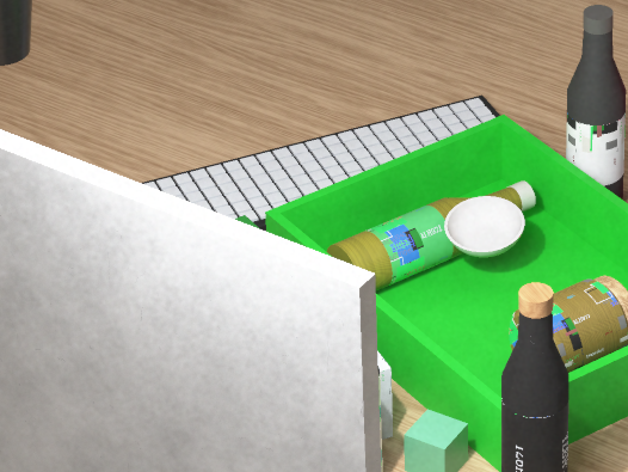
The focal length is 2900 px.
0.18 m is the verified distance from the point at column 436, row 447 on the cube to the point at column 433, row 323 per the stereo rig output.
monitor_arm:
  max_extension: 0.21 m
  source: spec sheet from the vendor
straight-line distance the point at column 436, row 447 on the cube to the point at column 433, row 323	0.18 m
